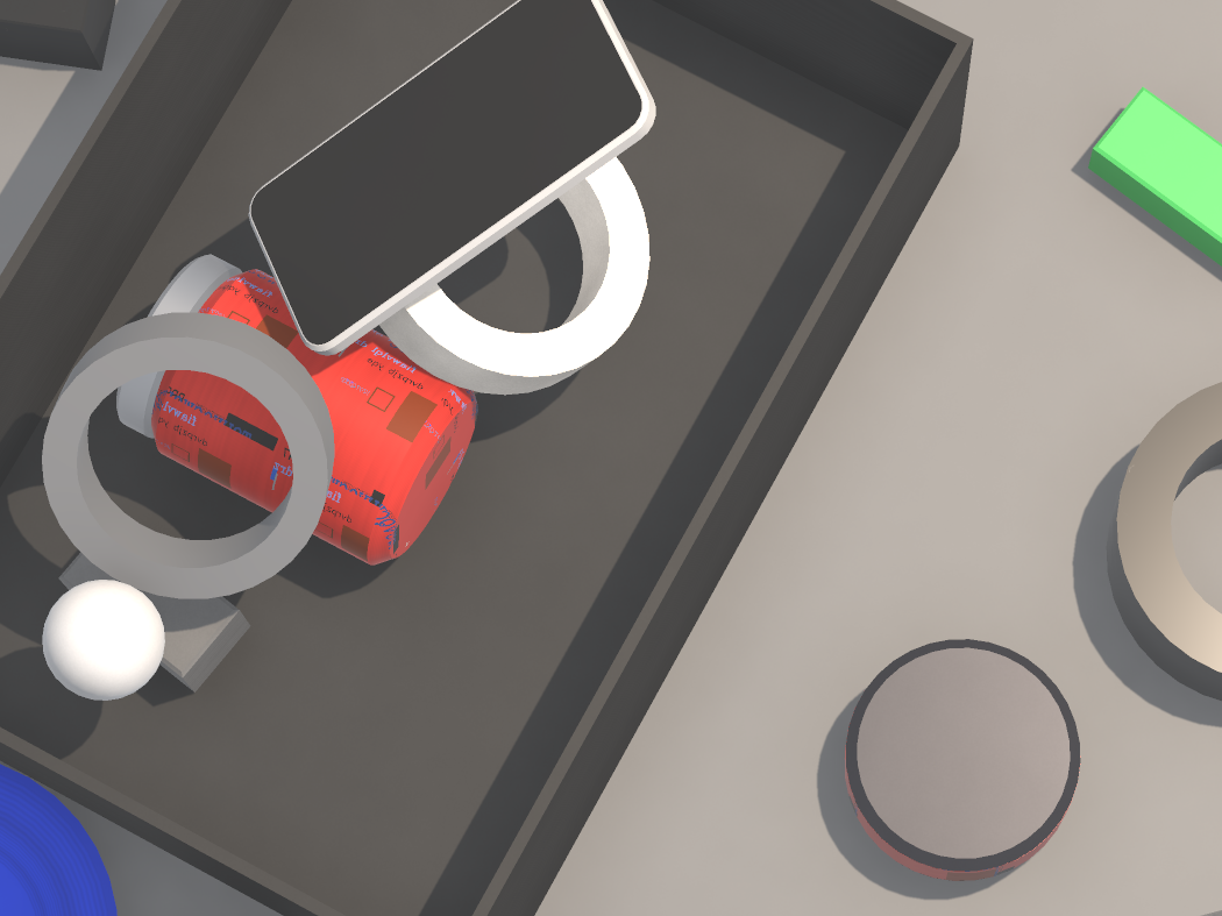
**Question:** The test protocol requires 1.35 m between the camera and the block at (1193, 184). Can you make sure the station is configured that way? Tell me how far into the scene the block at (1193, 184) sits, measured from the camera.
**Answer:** Approximately 1.45 m.

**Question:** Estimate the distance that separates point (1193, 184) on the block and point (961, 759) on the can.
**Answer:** Approximately 0.24 m.

